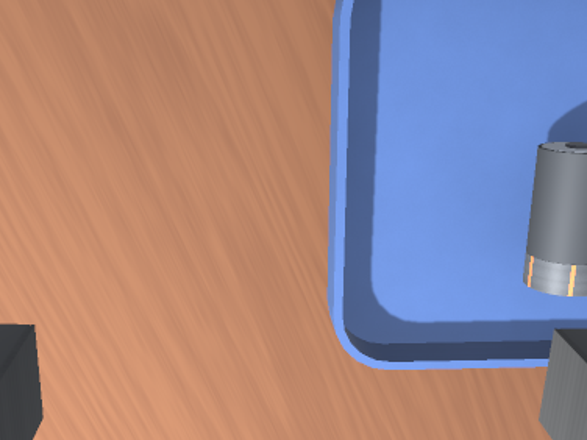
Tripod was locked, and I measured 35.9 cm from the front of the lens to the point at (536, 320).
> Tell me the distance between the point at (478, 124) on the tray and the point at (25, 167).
20 cm
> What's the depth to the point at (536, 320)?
35.9 cm
